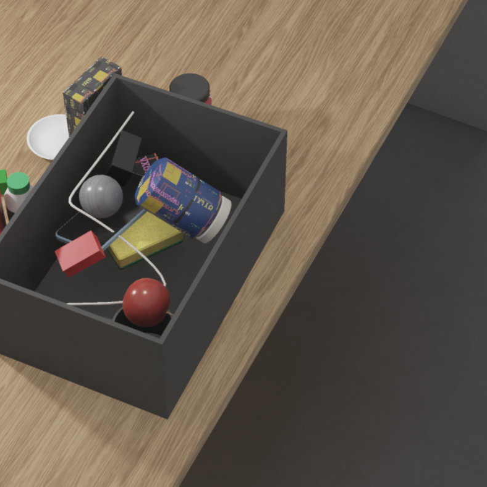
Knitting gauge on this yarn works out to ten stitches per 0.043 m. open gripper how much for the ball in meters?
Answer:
0.06 m
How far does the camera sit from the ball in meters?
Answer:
1.88 m
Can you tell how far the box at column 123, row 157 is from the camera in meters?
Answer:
1.95 m
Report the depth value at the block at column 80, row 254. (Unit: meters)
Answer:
1.85 m
